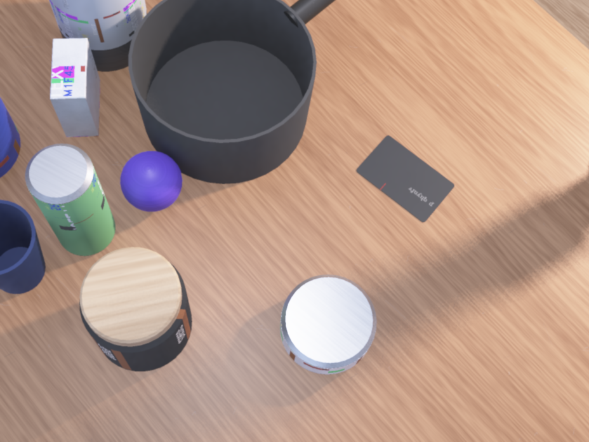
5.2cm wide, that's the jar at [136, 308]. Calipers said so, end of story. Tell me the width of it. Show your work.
Real size = 5.2 cm (from the question)
So the width is 5.2 cm.
